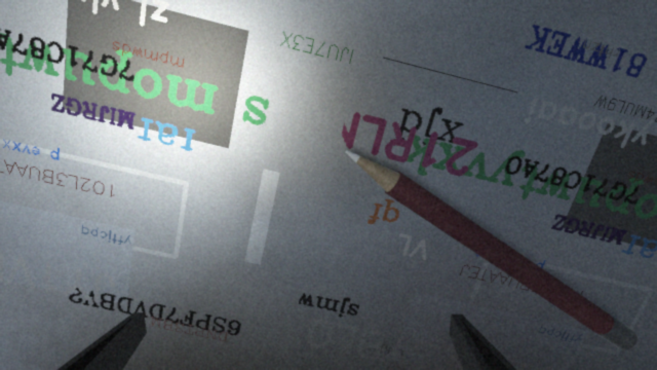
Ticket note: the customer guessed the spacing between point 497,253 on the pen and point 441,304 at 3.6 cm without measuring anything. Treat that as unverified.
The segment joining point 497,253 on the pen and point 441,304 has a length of 3.4 cm.
